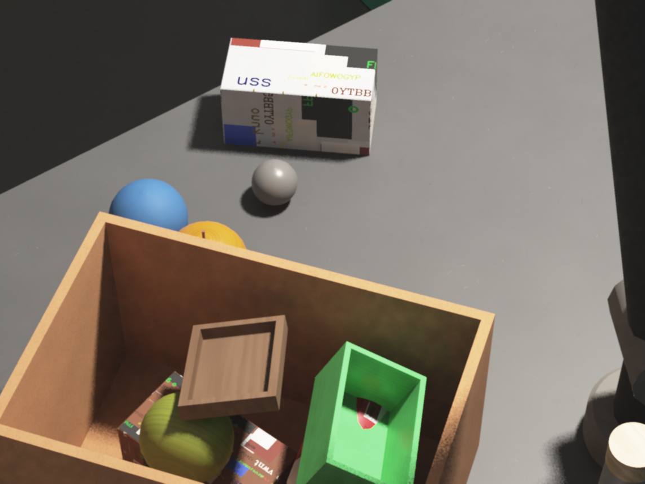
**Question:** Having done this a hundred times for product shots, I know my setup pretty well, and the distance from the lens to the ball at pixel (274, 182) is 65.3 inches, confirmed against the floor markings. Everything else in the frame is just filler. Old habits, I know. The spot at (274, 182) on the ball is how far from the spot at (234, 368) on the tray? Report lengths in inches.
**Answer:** 12.8 inches

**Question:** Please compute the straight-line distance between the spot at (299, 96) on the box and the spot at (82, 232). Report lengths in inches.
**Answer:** 9.9 inches

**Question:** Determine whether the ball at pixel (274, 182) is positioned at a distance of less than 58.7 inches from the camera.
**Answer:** no

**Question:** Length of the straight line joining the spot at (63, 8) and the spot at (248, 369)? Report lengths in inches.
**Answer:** 76.8 inches

